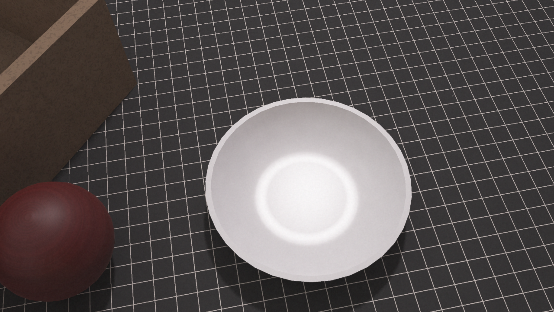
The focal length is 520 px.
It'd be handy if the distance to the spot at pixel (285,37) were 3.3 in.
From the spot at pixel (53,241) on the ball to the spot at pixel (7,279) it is 1.1 in.
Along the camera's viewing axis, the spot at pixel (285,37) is 14.2 in out.
